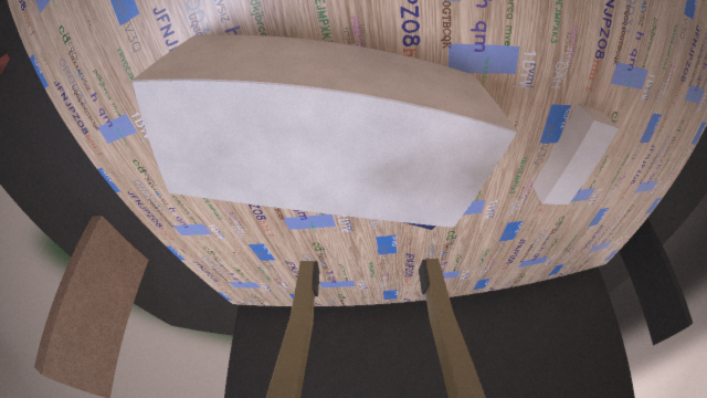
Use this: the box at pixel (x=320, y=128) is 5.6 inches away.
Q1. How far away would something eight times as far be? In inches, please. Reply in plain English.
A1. It works out to 44.8 inches.

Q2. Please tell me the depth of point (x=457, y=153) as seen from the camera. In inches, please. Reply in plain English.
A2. The depth is 6 inches.

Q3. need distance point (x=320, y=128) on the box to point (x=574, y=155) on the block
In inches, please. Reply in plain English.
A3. It comes to 9.8 inches.

